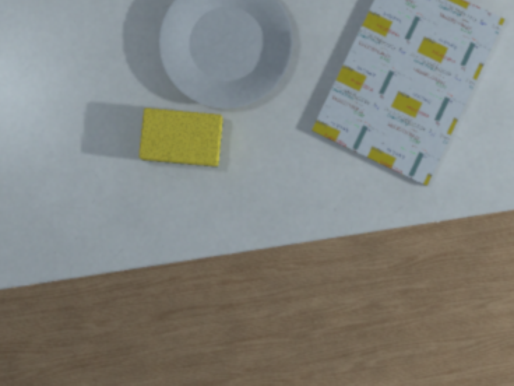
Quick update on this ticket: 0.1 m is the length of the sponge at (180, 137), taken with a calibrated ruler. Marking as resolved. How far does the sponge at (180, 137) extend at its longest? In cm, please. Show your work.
Actual size ≈ 10.0 cm (as stated)
No estimate is needed, so the answer is 10.0 cm.
